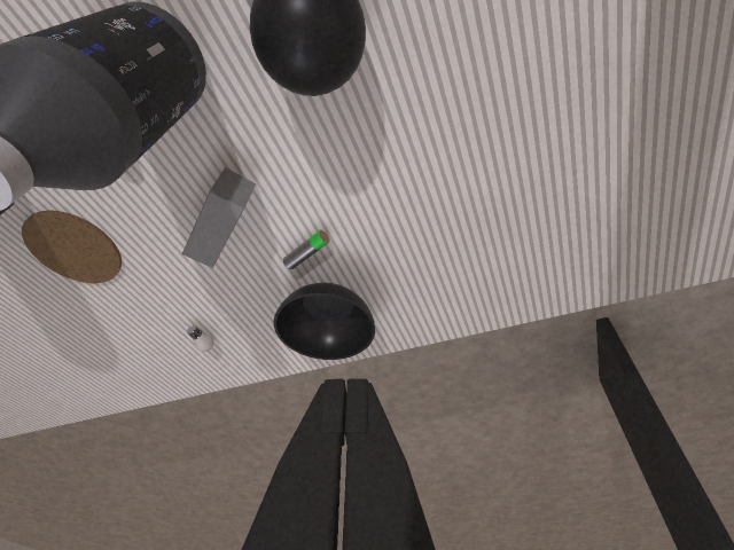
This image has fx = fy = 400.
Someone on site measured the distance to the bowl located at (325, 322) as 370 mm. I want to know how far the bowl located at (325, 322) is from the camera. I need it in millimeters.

370 mm

